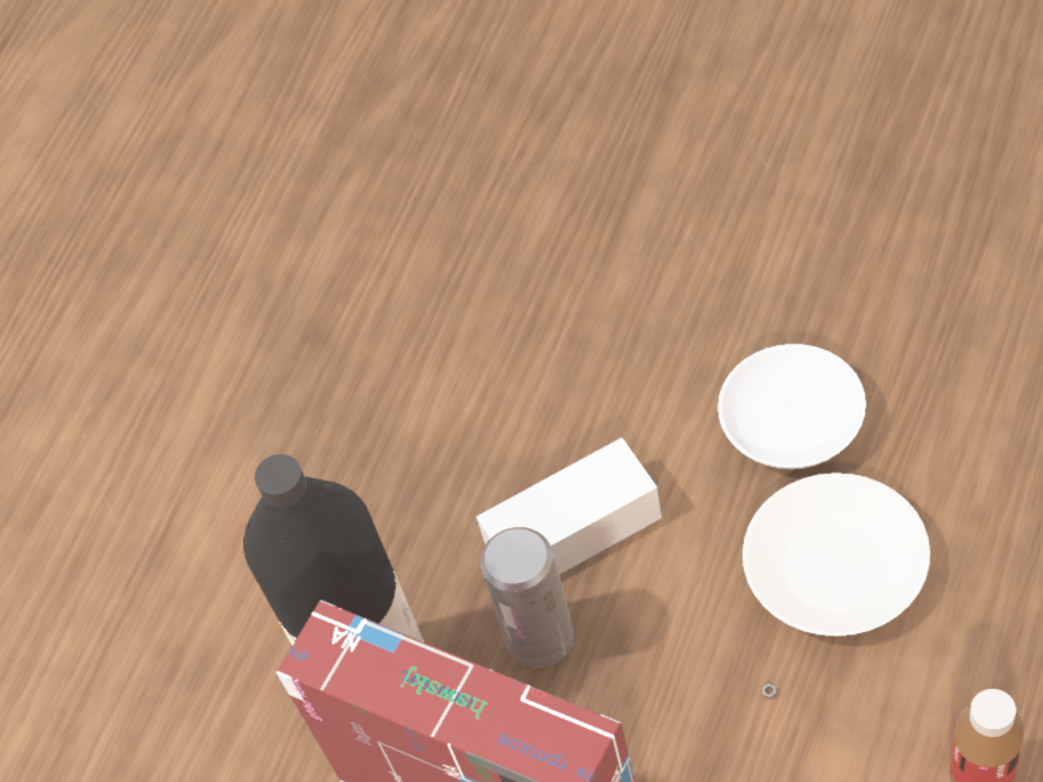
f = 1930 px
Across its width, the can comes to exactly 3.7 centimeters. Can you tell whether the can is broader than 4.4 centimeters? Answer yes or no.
no
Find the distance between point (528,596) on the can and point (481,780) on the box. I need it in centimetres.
18.9 centimeters
